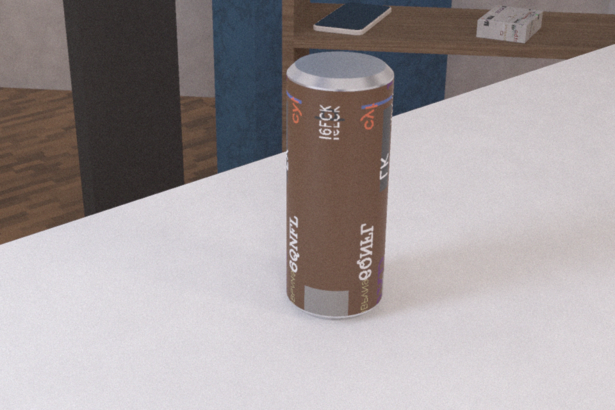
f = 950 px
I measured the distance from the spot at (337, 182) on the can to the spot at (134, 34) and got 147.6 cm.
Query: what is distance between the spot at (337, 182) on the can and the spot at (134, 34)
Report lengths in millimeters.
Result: 1476mm.
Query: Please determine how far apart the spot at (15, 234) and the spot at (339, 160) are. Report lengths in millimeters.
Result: About 1825mm.
